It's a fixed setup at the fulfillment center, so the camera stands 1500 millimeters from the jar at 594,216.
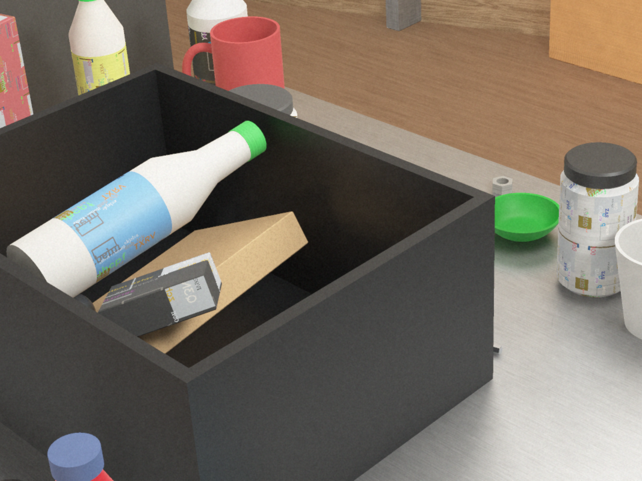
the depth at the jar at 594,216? 1500 millimeters.
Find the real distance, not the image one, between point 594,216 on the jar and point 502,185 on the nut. 291 millimeters.
